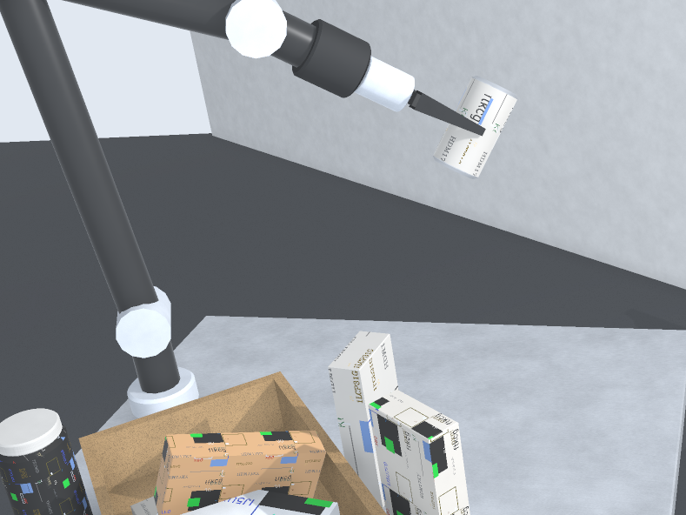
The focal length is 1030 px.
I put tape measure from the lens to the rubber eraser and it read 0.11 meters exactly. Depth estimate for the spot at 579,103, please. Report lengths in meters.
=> around 3.551 meters
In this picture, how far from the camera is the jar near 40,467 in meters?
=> around 1.124 meters
